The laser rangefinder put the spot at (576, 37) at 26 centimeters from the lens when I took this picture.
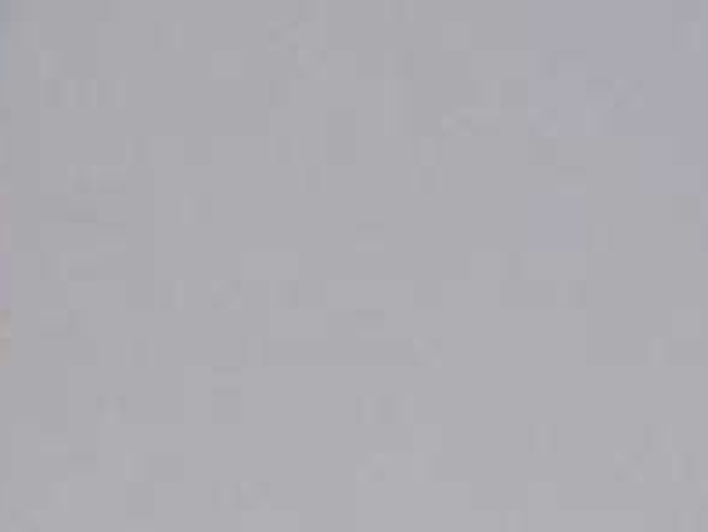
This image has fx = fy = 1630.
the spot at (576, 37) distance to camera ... 26 centimeters
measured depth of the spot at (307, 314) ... 24 centimeters
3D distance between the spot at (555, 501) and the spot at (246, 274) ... 6 centimeters
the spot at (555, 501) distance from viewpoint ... 25 centimeters
